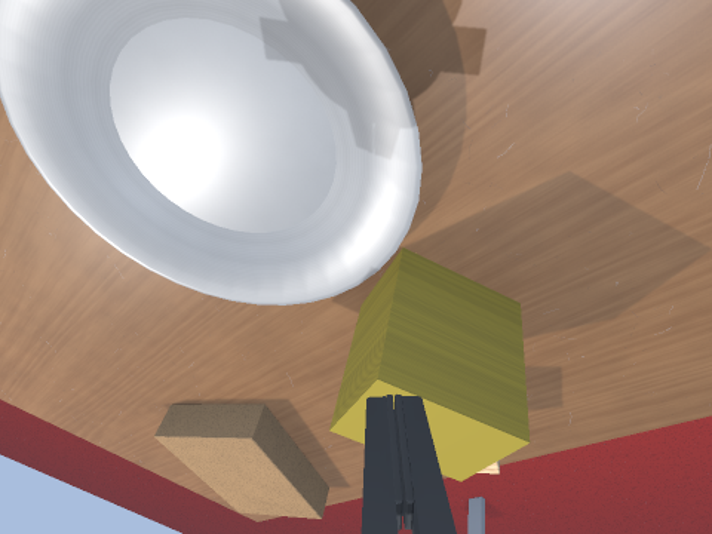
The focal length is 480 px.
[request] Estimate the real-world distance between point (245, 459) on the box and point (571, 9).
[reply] 0.444 metres.
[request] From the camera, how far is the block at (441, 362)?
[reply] 0.246 metres.
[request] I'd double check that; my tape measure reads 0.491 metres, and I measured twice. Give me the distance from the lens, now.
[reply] 0.491 metres.
